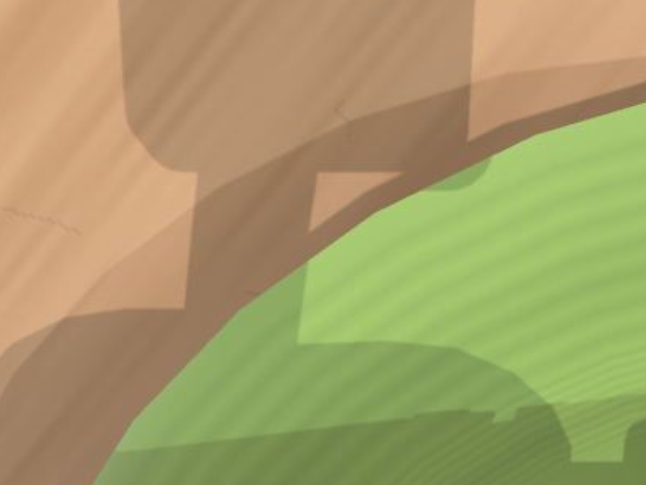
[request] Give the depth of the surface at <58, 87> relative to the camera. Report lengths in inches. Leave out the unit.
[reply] 3.9
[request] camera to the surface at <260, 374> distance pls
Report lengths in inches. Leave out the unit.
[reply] 3.8
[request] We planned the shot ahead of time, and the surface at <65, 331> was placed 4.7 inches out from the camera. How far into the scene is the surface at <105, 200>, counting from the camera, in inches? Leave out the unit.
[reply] 4.4
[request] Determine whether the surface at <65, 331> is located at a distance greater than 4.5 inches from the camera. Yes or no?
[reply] yes
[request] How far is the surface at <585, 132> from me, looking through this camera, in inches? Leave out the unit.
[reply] 3.5
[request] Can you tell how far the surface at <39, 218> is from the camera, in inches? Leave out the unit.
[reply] 4.5
